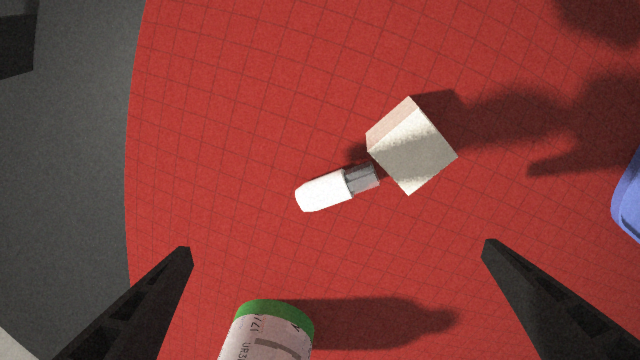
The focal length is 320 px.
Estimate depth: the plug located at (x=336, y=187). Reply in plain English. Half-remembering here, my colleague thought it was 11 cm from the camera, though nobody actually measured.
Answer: I'd estimate 15.6 cm.
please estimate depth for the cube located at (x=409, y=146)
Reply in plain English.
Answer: That's 12.7 cm.
